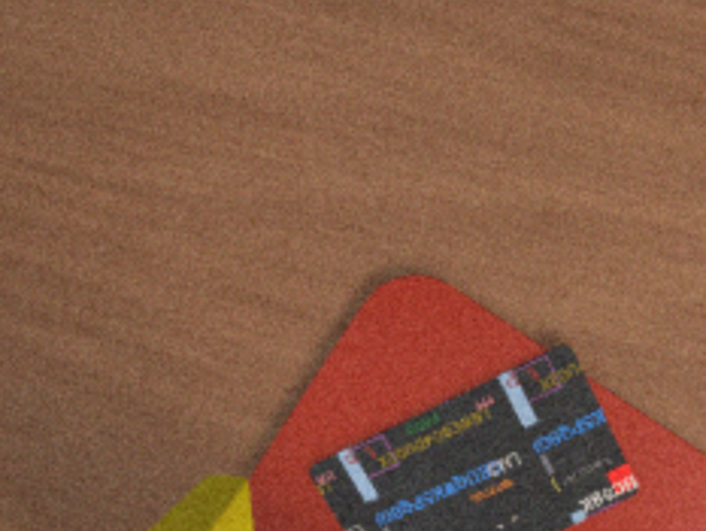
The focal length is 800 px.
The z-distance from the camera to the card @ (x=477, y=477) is 228 millimetres.
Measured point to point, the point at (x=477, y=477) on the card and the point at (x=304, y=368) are 60 millimetres apart.
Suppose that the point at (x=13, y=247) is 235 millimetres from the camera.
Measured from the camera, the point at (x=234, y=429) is 237 millimetres away.
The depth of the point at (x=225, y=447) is 238 millimetres.
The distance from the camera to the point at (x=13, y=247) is 235 millimetres.
